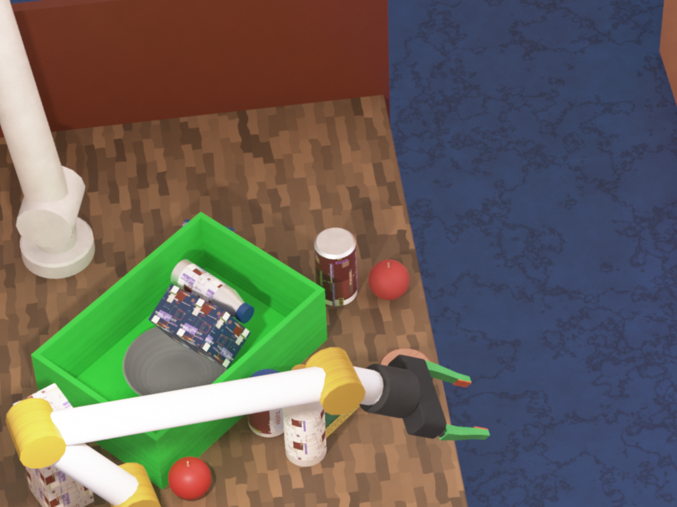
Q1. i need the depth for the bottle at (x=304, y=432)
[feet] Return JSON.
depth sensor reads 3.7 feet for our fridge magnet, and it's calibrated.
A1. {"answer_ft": 12.2}

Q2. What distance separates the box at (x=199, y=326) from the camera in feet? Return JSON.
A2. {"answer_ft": 12.5}

